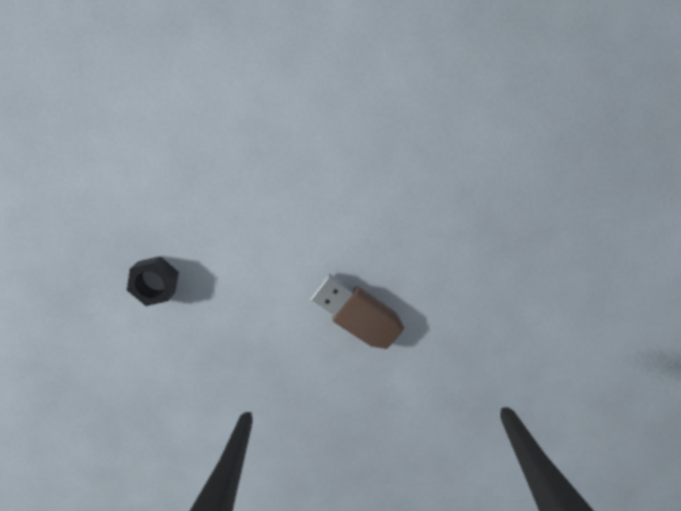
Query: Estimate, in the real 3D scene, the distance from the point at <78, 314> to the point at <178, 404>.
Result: My estimate is 5.6 cm.
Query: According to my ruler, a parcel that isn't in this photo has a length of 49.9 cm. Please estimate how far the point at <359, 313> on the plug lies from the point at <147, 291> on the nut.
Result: Around 8.3 cm.
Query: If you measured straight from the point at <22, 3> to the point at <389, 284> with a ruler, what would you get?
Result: Roughly 15.6 cm.
